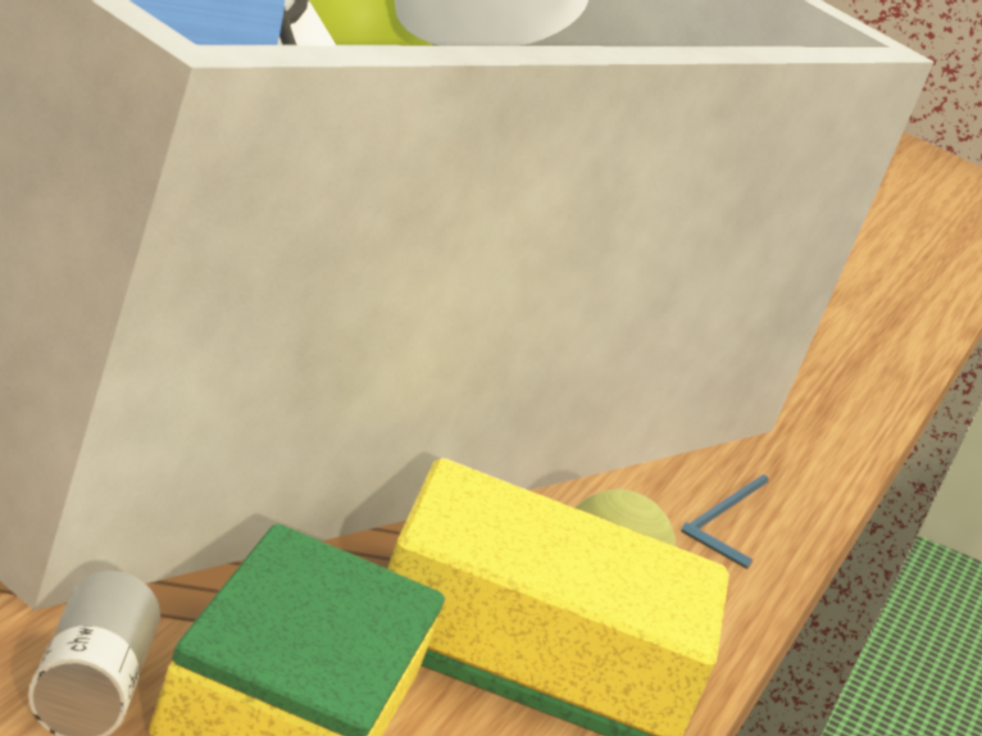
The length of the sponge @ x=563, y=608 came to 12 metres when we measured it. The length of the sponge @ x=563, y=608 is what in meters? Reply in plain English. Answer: About 0.1 metres, going by the photo. Is 12 metres a typo?
